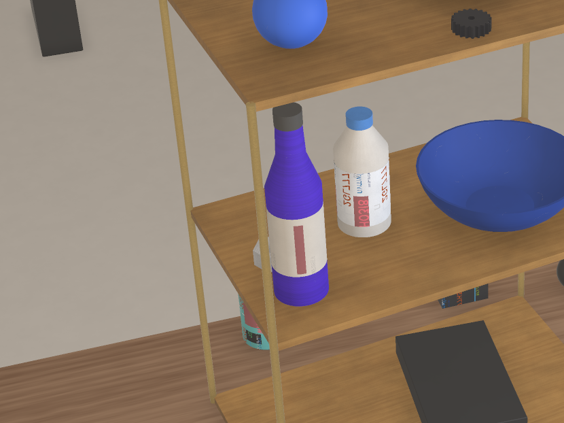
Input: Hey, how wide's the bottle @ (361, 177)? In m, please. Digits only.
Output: 0.06
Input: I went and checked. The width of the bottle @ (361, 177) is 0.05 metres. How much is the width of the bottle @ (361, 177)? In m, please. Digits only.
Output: 0.05
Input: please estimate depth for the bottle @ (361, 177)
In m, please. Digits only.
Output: 1.39
